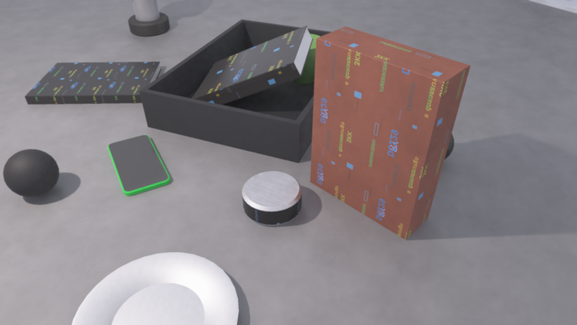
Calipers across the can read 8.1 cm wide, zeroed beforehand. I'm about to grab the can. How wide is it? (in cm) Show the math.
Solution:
Actual size ≈ 8.1 cm (given)
Answer: 8.1 cm
